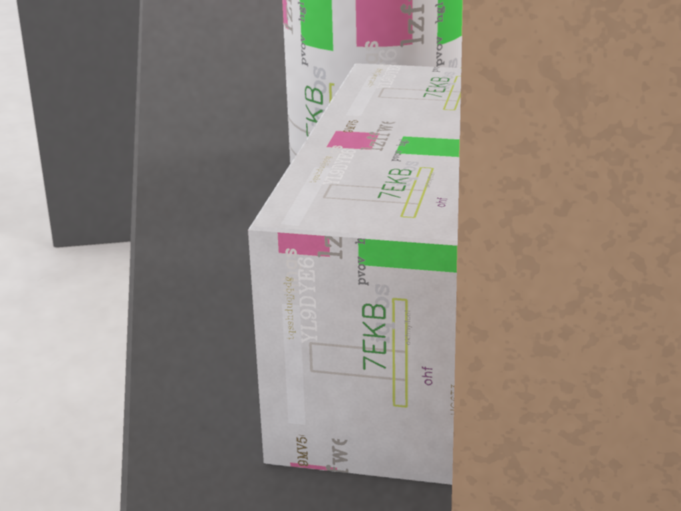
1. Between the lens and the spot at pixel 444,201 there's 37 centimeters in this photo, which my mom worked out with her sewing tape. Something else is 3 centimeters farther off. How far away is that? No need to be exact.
40 centimeters
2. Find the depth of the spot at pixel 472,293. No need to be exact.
26 centimeters
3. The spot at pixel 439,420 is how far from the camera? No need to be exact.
37 centimeters
